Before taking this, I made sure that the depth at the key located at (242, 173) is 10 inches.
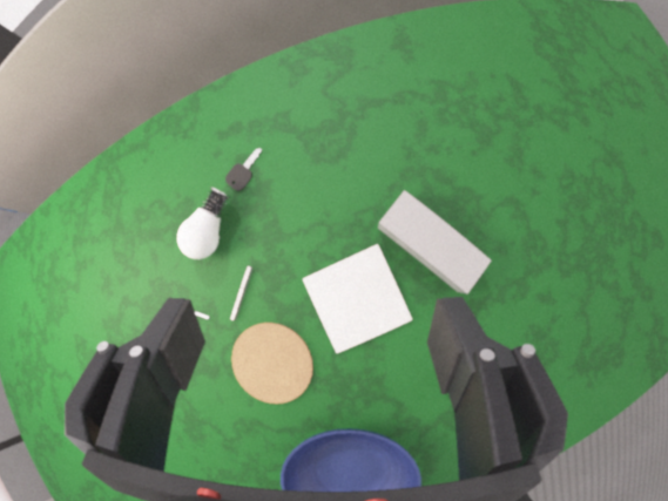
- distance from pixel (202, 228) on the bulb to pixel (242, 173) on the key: 2 inches
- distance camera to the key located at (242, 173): 10 inches
